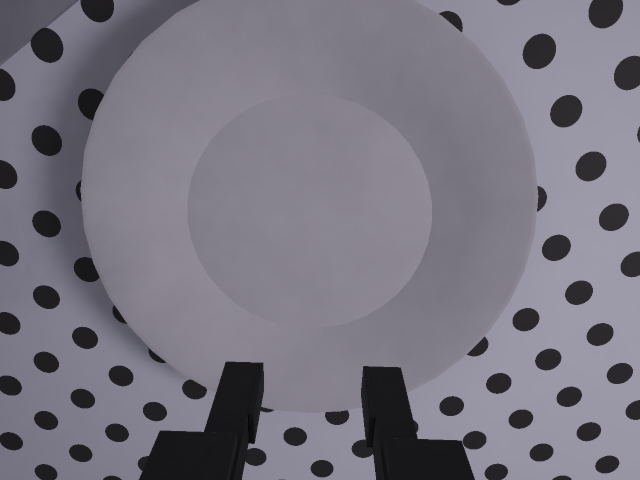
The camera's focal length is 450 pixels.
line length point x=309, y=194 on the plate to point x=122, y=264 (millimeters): 115
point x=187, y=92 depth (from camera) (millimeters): 231
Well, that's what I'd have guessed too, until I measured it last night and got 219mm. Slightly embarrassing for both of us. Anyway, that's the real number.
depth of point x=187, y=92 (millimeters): 219
